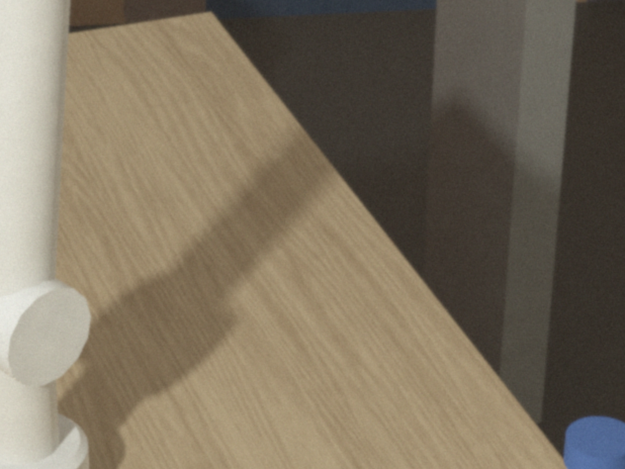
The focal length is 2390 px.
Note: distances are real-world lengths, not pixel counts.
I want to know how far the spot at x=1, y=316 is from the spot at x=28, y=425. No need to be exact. Taking depth into account, the spot at x=1, y=316 and the spot at x=28, y=425 are 7 centimetres apart.
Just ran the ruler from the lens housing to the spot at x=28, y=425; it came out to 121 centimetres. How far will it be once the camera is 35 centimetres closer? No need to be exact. That comes to 86 centimetres.
